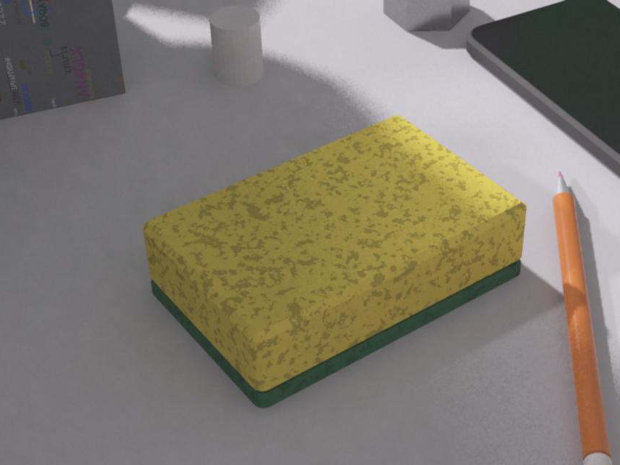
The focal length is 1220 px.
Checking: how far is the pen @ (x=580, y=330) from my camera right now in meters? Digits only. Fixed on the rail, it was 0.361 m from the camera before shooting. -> 0.361
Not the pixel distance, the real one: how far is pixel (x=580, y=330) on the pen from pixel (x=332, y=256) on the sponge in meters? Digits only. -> 0.077
